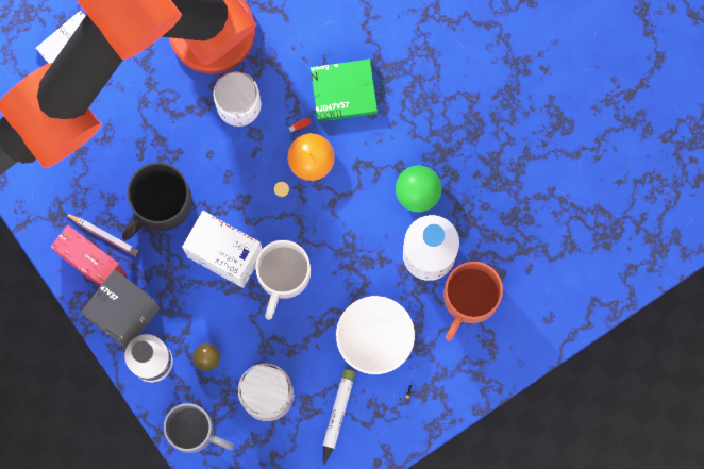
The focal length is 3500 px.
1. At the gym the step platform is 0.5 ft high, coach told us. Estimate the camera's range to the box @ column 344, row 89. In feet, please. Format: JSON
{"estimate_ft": 16.5}
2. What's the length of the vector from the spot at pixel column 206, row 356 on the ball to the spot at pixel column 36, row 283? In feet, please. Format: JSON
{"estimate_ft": 2.4}
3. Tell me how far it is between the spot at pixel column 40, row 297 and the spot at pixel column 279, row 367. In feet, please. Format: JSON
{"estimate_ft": 2.8}
